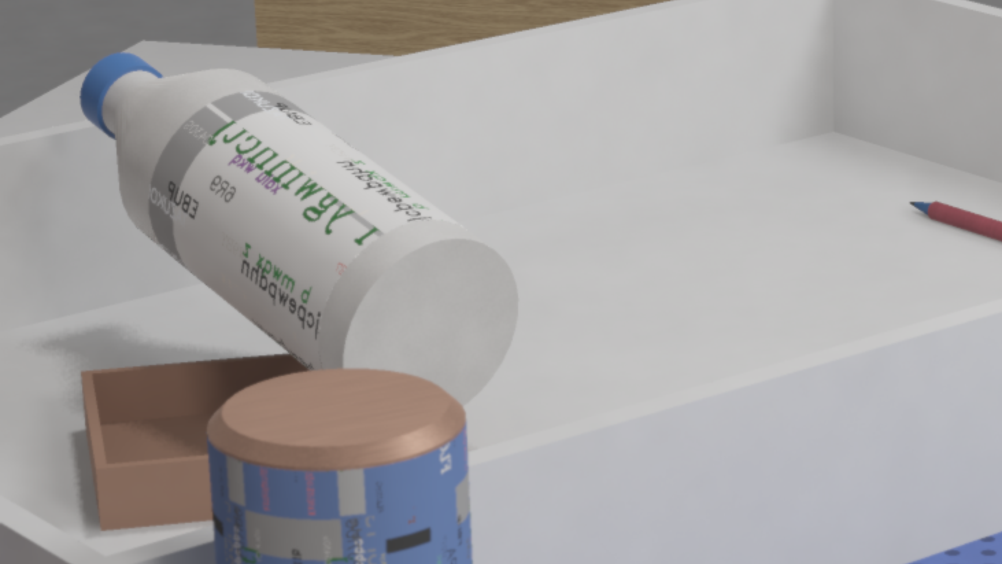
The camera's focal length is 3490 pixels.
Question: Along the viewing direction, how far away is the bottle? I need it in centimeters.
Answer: 115cm

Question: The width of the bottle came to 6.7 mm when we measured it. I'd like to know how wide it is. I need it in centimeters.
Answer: About 6.7cm, going by the photo. Is 6.7 mm a typo?

